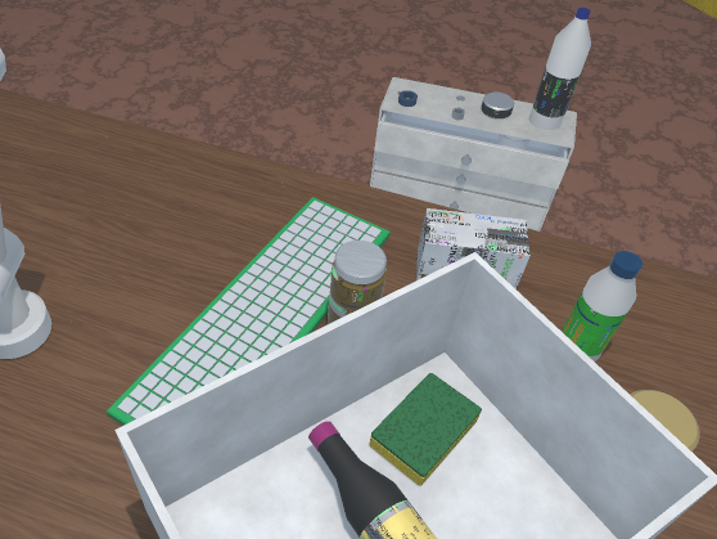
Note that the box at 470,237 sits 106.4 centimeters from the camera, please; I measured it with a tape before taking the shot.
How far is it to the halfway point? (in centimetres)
53.2 cm
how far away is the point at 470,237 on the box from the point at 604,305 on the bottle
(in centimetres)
23 cm
